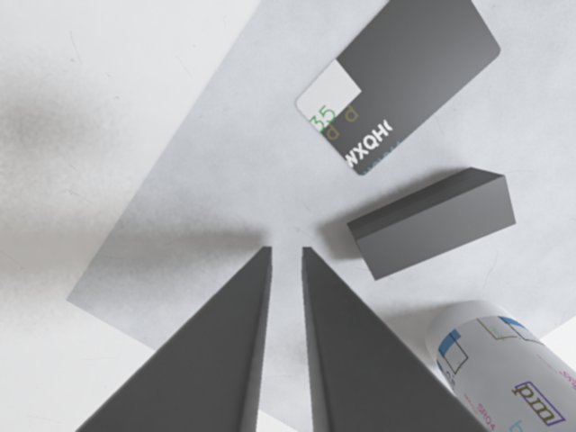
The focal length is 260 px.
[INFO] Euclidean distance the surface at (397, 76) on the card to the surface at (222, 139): 0.093 m.
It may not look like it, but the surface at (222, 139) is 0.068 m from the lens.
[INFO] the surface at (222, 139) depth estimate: 0.068 m.
